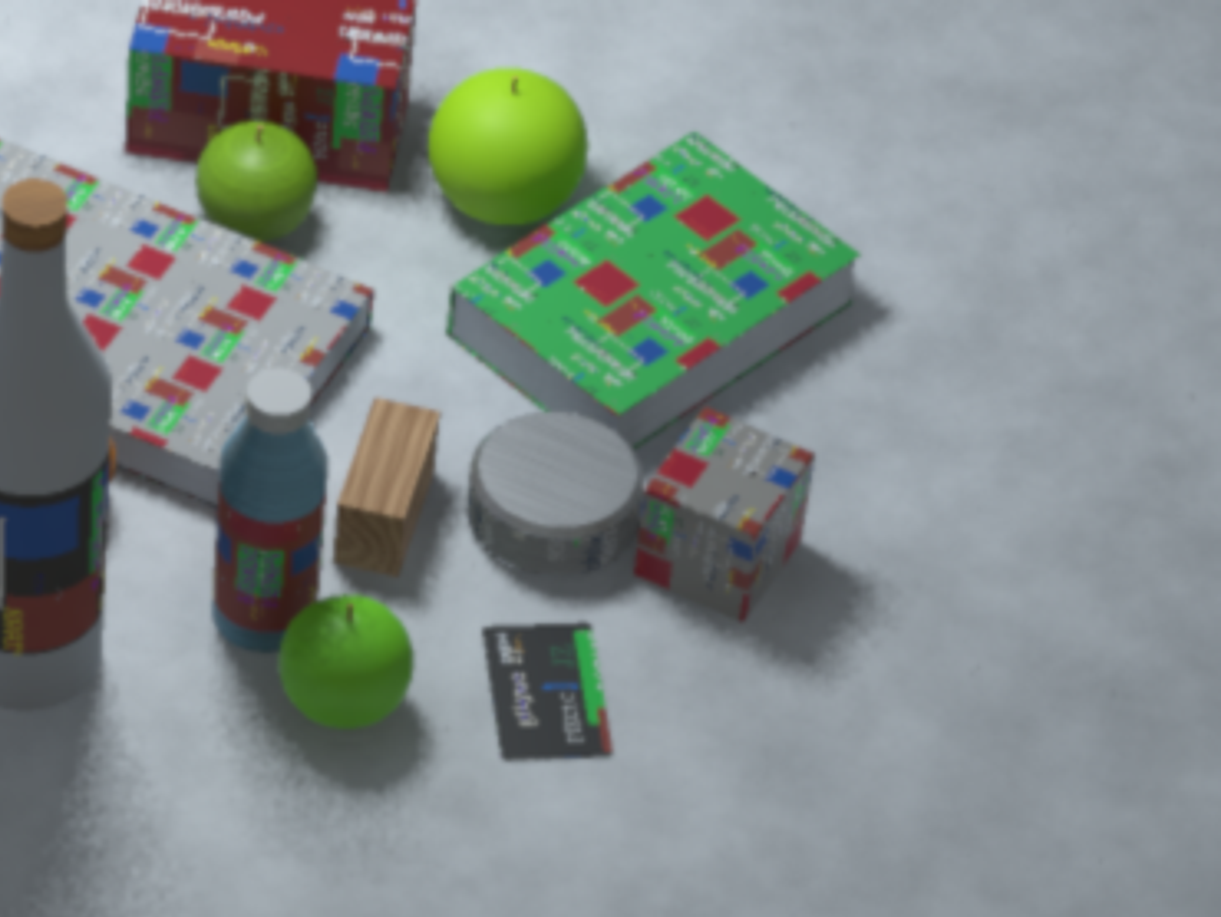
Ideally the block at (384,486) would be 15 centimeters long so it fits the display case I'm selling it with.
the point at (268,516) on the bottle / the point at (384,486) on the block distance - 11 centimeters
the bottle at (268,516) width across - 5 centimeters
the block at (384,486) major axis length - 8 centimeters
